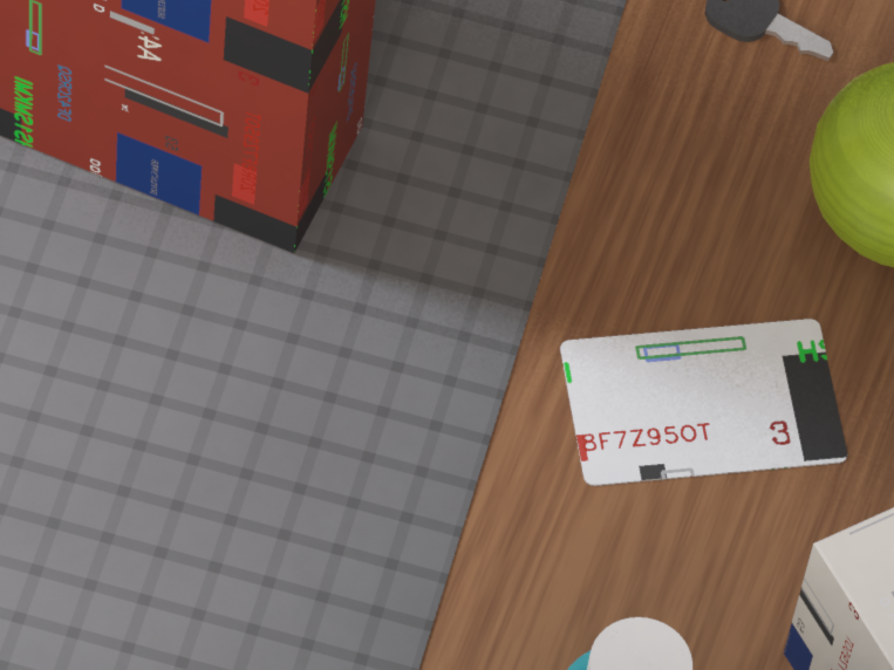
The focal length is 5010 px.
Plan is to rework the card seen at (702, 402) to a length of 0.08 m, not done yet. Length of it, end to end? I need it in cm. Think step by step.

Distance from the camera ≈ 161.4 cm
Edge pixels: (572, 414), (833, 389)
Apparent span = √((833 - 572)² + (414 - 389)²) = 262 px
Real span = distance from the camera × apparent span / focal length = 161.4 × 262 / 5010 = 8.4 cm
